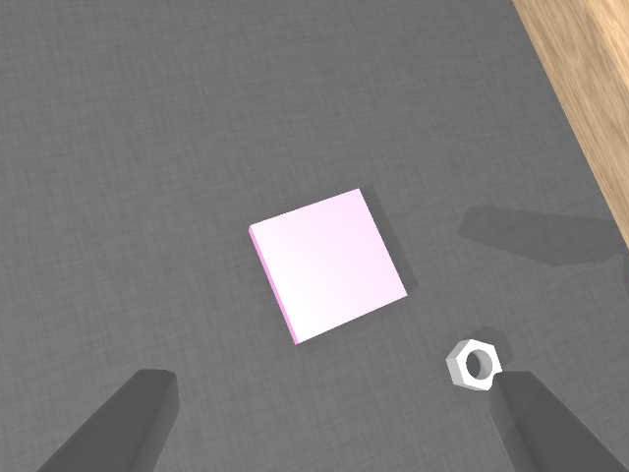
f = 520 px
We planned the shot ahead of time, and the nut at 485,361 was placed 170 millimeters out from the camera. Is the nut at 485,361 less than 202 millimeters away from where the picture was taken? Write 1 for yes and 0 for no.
1
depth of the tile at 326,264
It's 164 millimeters away.
